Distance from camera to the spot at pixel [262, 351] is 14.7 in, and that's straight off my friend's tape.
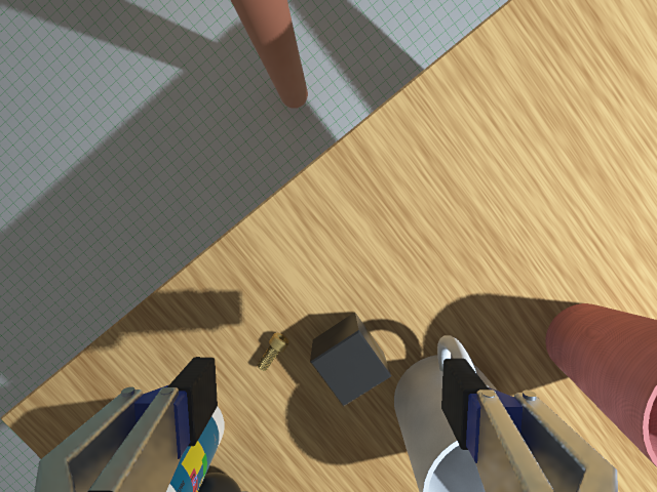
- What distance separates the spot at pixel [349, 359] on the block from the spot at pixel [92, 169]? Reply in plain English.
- 60.2 in
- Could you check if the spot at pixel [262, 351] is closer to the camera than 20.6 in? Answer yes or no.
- yes
